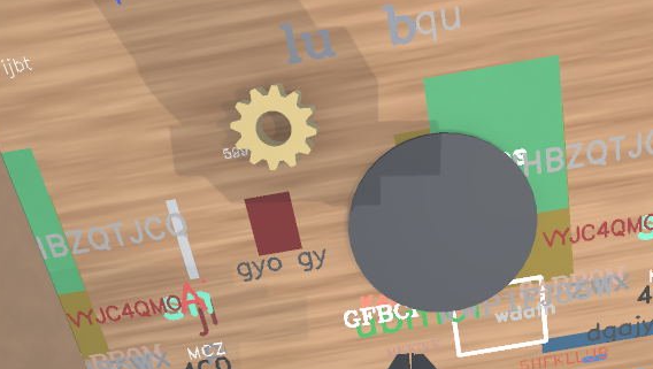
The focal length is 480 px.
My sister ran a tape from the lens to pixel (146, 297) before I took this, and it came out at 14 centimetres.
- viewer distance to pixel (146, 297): 14 centimetres
